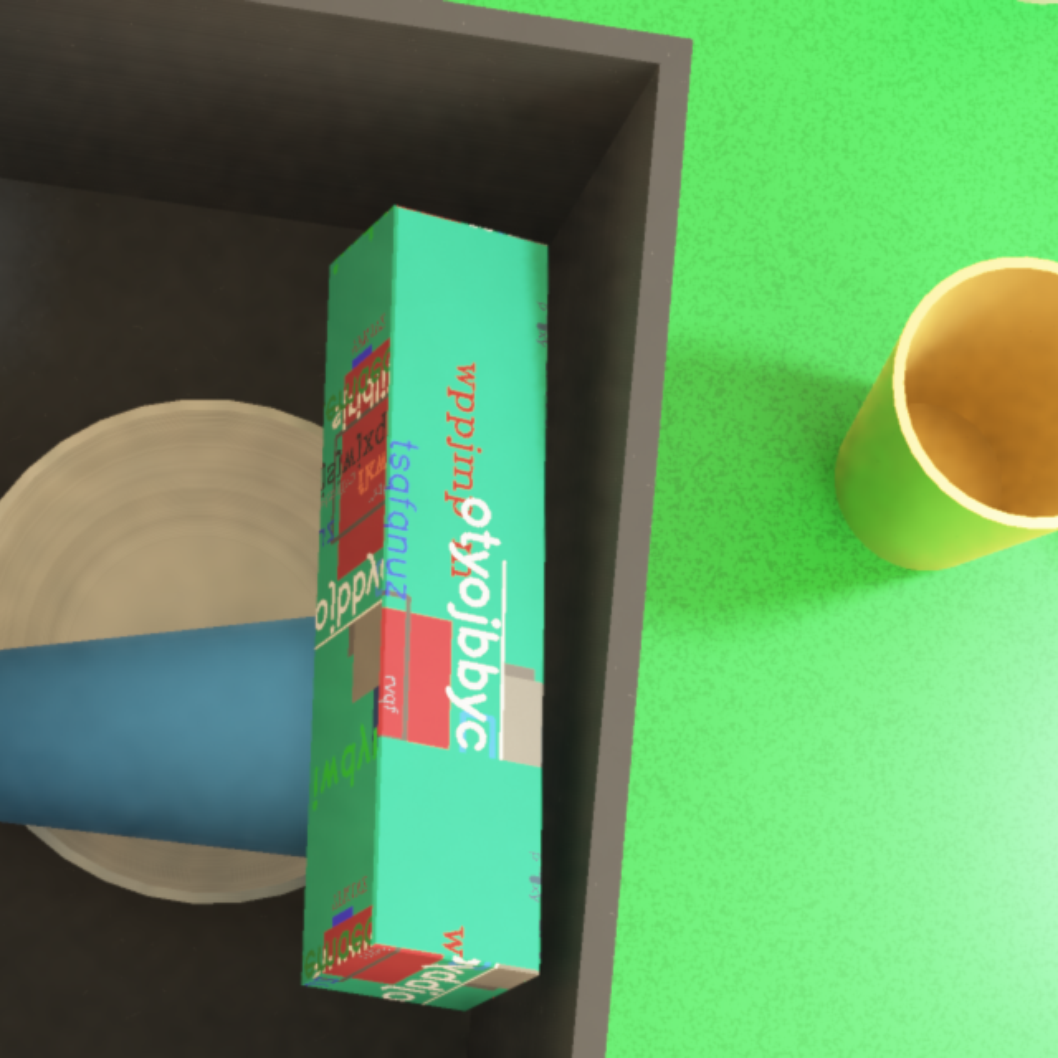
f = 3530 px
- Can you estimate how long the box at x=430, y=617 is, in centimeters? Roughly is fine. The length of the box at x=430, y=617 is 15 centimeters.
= 15
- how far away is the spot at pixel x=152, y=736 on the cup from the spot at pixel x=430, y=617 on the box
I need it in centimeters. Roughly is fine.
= 7
